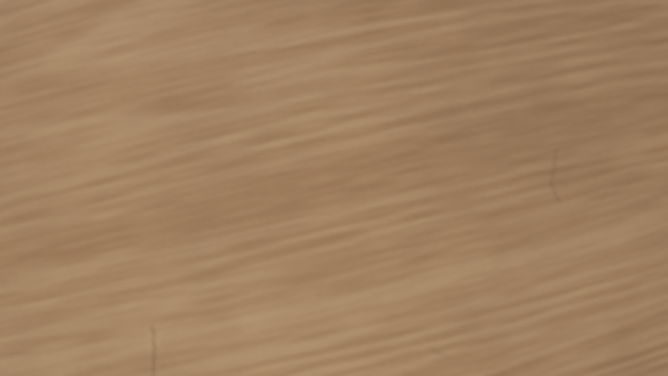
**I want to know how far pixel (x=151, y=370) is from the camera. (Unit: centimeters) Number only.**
14.7

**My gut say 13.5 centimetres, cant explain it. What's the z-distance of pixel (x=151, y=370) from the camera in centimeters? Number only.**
14.7

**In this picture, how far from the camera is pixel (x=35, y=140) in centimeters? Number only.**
14.8

